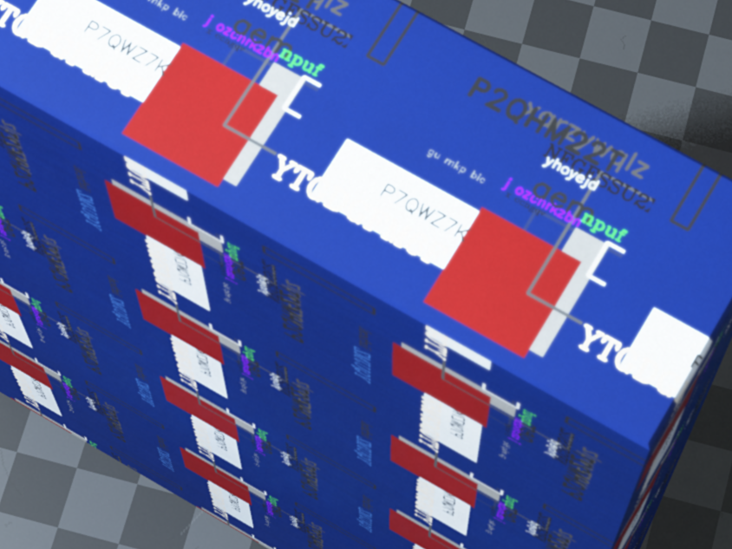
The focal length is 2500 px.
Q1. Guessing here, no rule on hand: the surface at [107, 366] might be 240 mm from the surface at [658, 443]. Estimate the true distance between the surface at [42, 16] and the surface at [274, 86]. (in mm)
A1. 46

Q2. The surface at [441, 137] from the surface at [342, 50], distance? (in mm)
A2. 26

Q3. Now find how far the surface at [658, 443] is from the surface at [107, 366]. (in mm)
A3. 204

